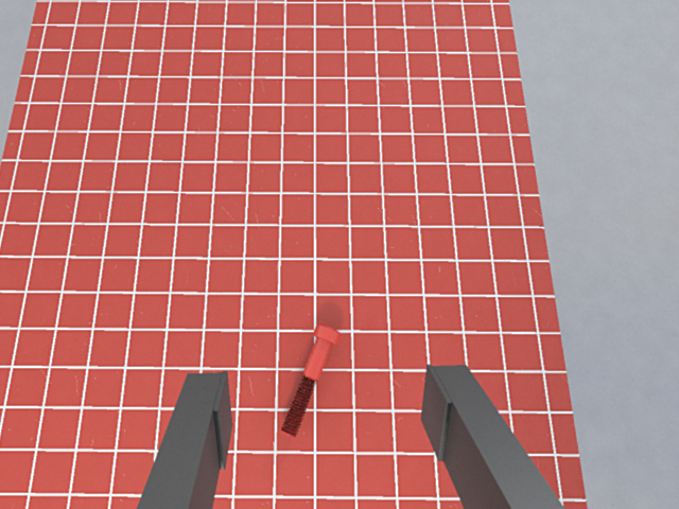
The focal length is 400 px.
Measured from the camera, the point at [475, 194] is 43.2 centimetres away.
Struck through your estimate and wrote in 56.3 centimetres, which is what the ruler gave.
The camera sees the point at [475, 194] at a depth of 56.3 centimetres.
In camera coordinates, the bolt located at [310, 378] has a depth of 45.5 centimetres.
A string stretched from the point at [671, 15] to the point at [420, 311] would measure 271.2 centimetres.
